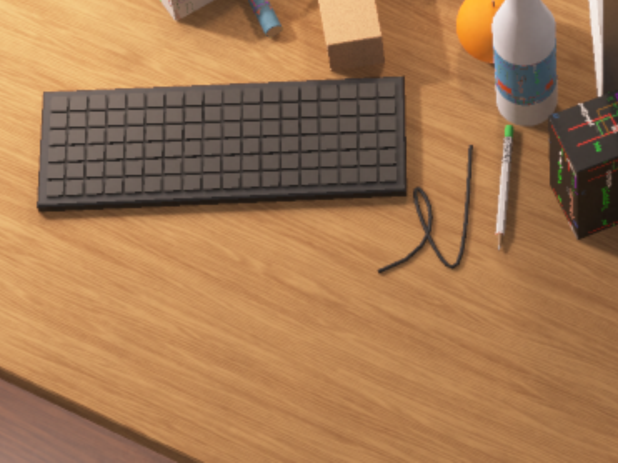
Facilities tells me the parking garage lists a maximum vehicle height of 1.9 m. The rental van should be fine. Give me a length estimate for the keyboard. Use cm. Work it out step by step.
Distance ≈ 288.3 cm
Edges: (40, 152), (406, 136)
Apparent size = √((406 − 40)² + (152 − 136)²) = 366 px
Focal length ≈ 2950 px
Physical size = distance × apparent size ÷ focal length = 288.3 × 366 ÷ 2950 = 35.8 cm
